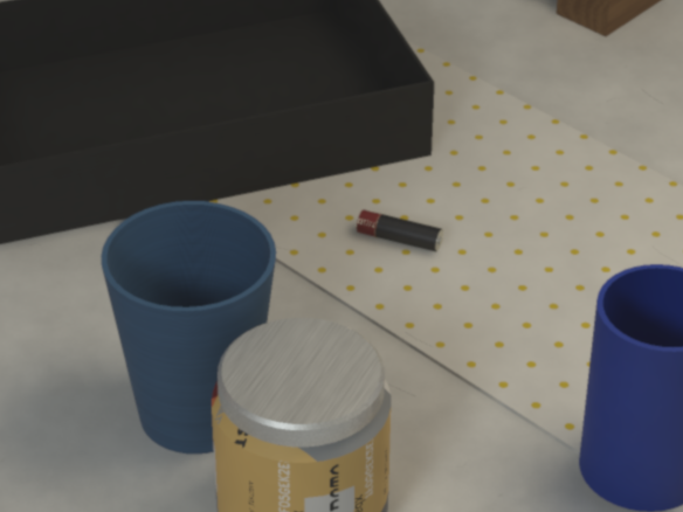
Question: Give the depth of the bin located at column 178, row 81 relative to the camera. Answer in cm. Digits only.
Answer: 136.2

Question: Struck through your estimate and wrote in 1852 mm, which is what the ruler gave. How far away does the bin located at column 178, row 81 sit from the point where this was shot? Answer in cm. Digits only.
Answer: 185.2

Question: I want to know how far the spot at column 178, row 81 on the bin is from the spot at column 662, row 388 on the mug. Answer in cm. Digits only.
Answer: 64.4

